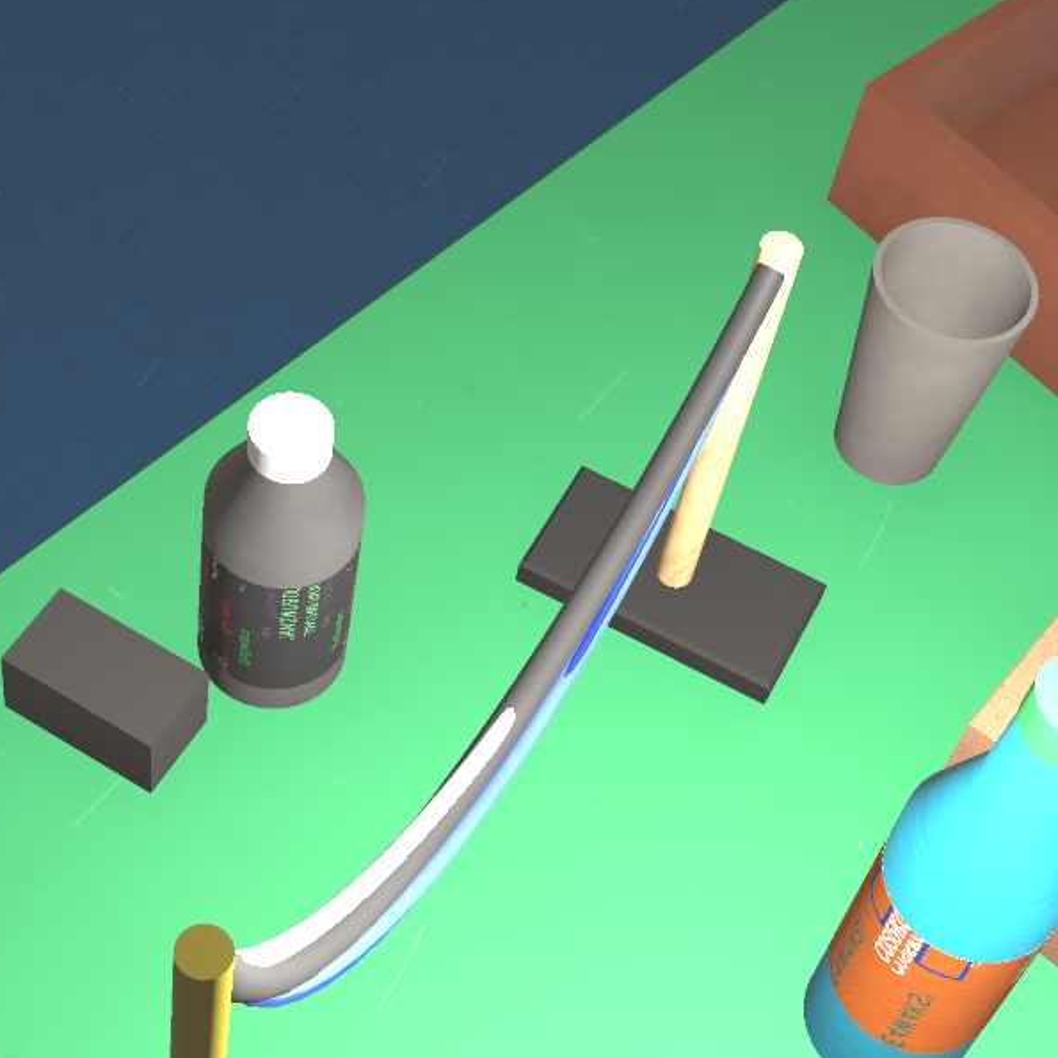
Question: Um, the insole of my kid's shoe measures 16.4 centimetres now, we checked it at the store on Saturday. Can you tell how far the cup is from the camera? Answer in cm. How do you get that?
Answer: Real span ≈ 5.8 cm
Edges: (863, 312), (984, 390)
Apparent span = √((984 − 863)² + (390 − 312)²) = 144 px
Focal length ≈ 2450 px
Depth = focal length × real span ÷ apparent span = 2450 × 5.8 ÷ 144 = 98.7 cm
